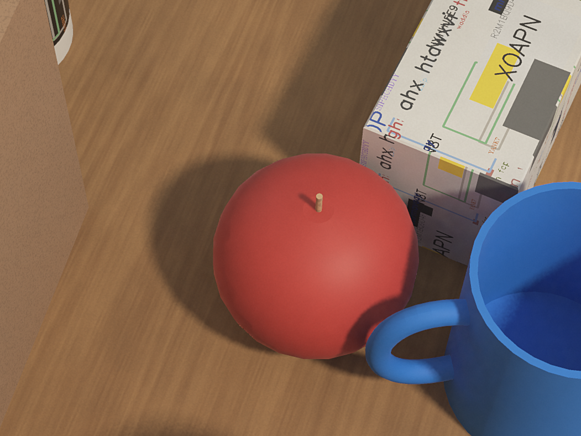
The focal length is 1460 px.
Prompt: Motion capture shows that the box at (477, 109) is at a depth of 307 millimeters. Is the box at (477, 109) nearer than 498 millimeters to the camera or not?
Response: Yep.

